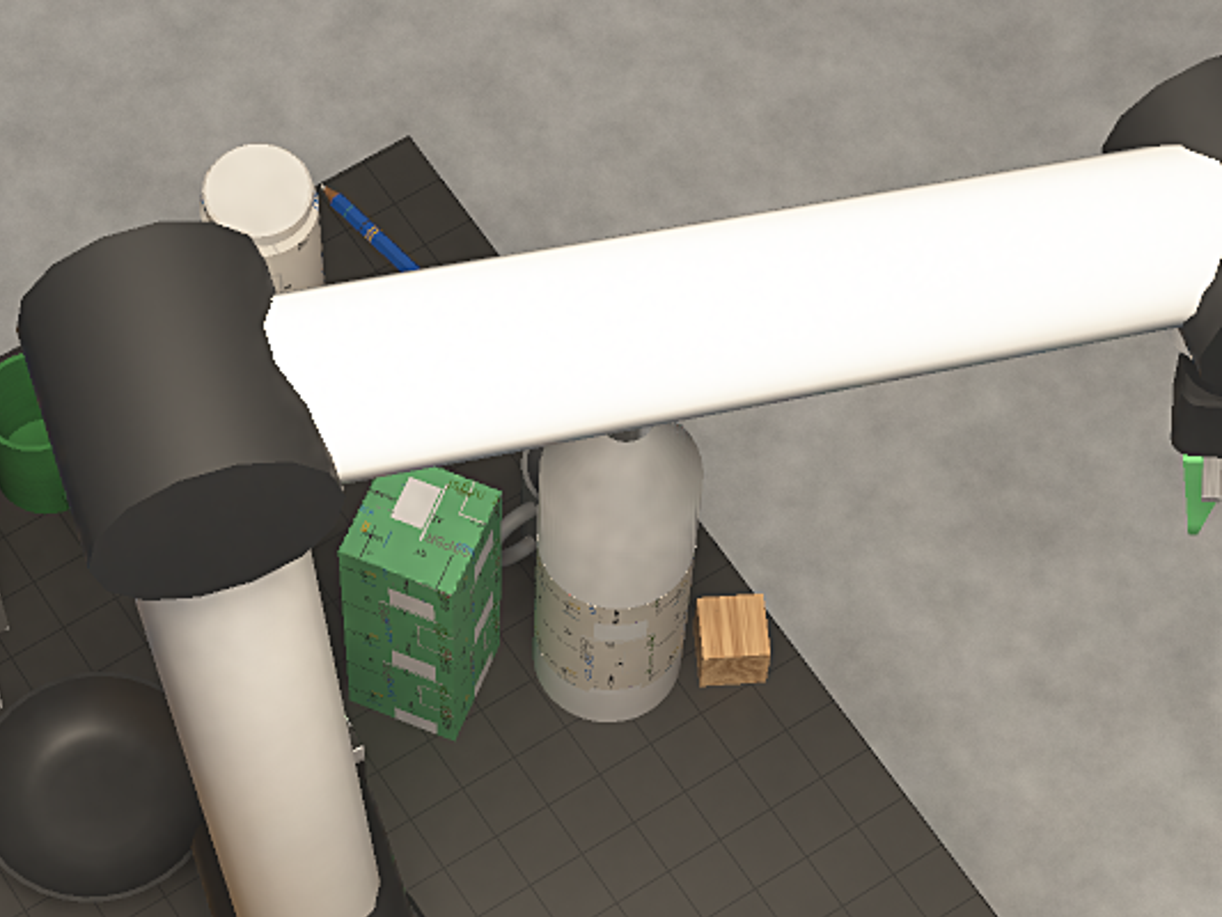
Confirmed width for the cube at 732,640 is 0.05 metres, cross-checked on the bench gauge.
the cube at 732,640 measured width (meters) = 0.05
